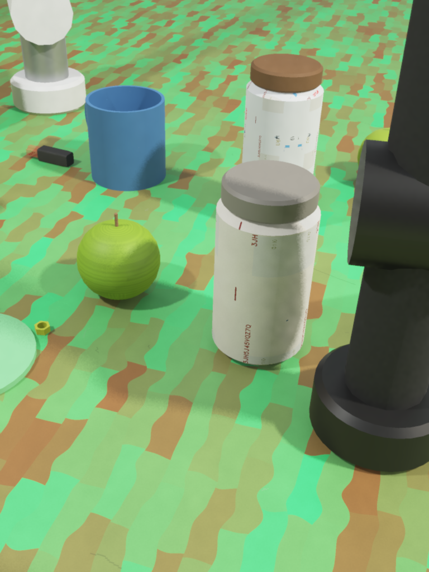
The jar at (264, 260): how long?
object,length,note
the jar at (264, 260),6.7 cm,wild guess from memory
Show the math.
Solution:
Depth ~ 42.3 cm
Edge pixels: (263, 365), (270, 160)
Size in the image = sqrt((270 - 263)**2 + (365 - 160)**2) = 205 px
Focal length ~ 660 px
Actual size = depth * size in the image / focal length = 42.3 * 205 / 660 = 13.1 cm
